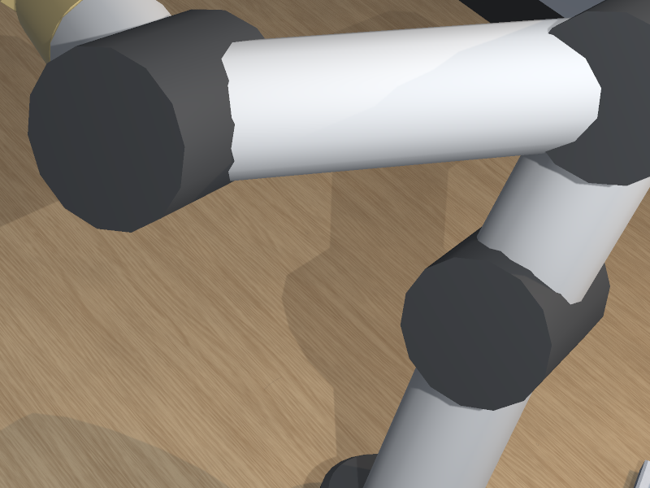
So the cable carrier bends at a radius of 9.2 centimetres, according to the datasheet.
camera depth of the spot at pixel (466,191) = 142.7 centimetres
